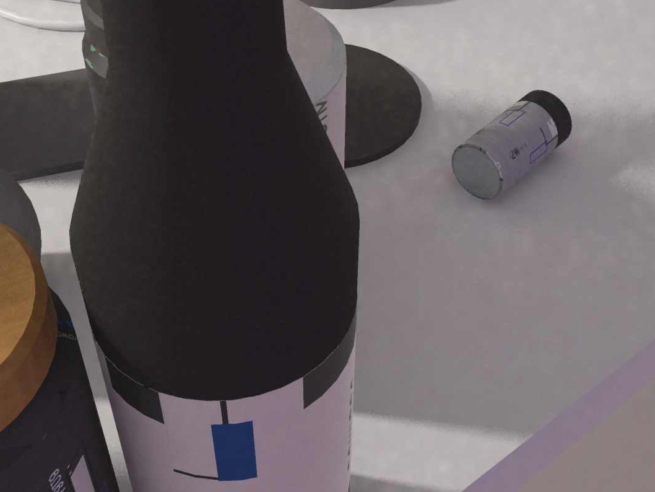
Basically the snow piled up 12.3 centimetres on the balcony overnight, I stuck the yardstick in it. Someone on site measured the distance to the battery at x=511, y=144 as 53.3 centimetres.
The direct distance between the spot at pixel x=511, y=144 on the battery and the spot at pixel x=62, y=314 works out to 30.8 centimetres.
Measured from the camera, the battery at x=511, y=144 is 53.3 centimetres away.
